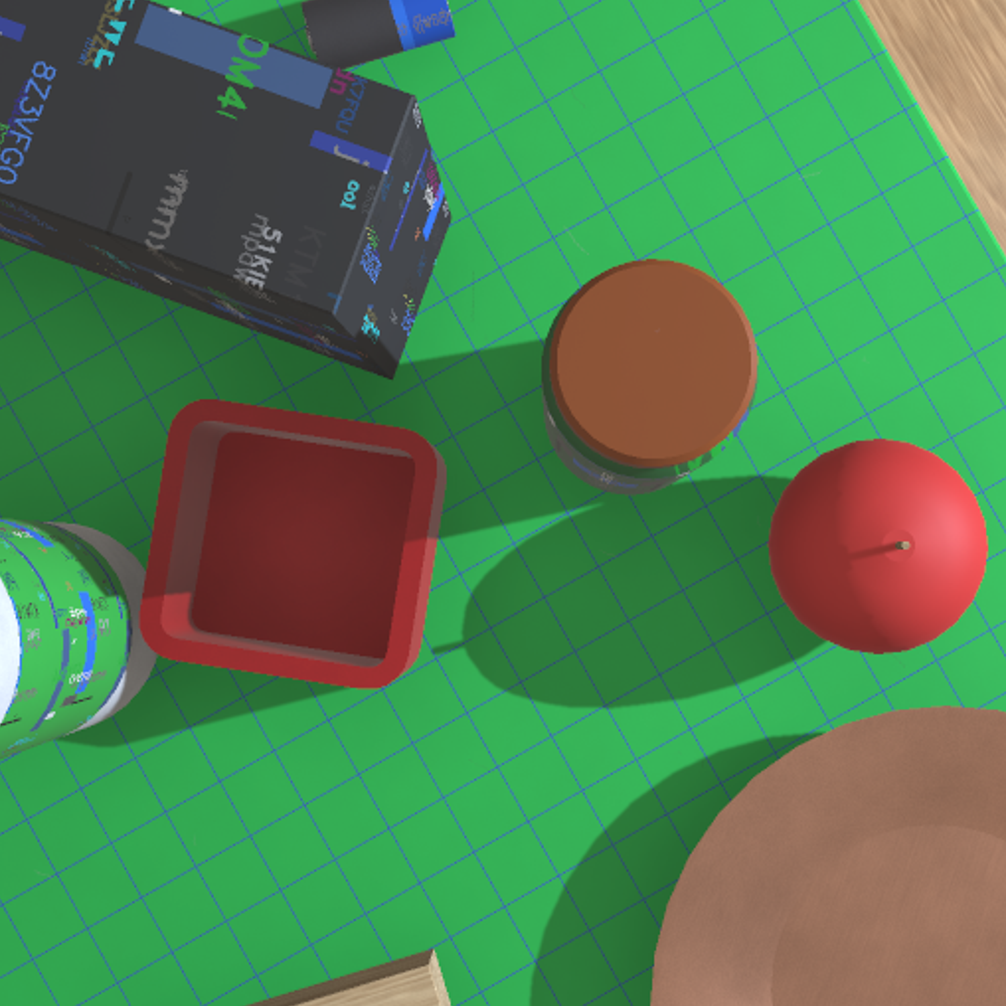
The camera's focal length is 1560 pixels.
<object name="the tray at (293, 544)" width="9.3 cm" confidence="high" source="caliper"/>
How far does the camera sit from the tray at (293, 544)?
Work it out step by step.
Actual size: about 9.3 cm (from the question)
Opposite edges: (155, 523), (430, 566)
Size in the image = sqrt((430 - 155)^2 + (566 - 523)^2) = 278 px
Distance = focal length * actual size / size in the image = 1560 * 9.3 / 278 = 52.2 cm
